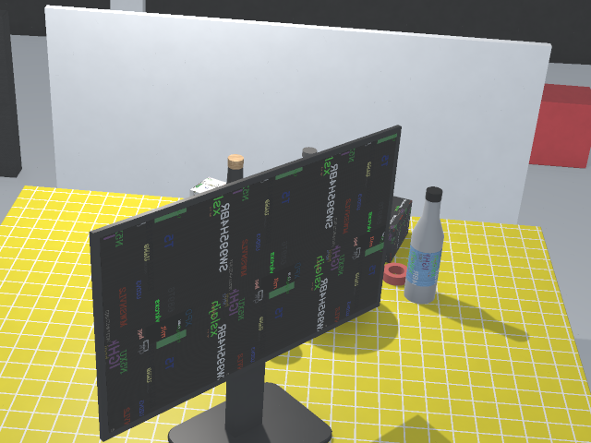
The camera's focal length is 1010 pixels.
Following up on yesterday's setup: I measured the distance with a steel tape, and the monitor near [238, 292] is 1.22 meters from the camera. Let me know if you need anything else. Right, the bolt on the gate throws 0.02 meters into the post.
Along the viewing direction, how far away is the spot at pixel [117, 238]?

1.05 meters.

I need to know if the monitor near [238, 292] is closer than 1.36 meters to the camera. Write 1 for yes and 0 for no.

1

